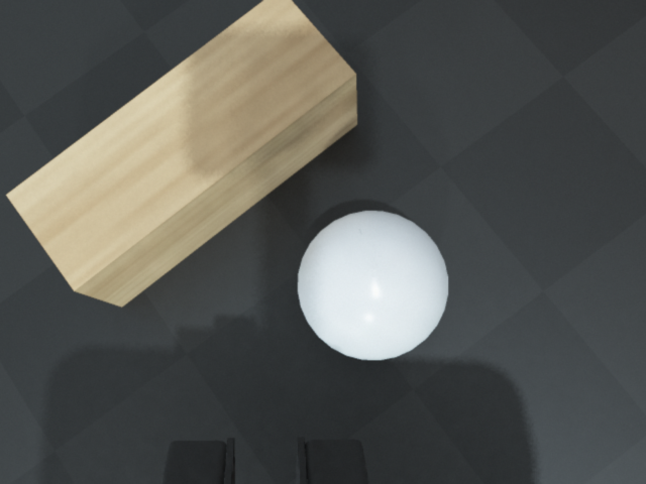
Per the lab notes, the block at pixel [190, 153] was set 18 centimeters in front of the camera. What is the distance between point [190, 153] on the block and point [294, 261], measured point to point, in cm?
4.8 centimeters
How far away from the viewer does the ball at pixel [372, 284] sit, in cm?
16.8 centimeters
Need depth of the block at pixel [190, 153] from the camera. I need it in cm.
18 centimeters
